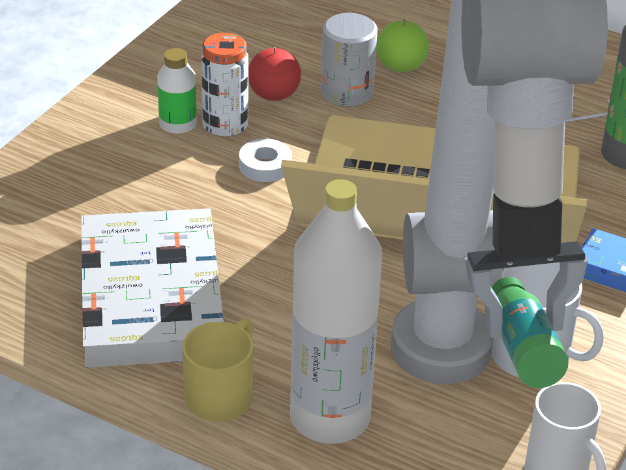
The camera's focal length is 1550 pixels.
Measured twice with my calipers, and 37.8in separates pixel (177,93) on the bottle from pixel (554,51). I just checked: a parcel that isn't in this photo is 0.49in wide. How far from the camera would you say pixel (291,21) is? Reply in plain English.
That's 91in.
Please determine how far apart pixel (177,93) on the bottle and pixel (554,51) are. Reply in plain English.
37.8in
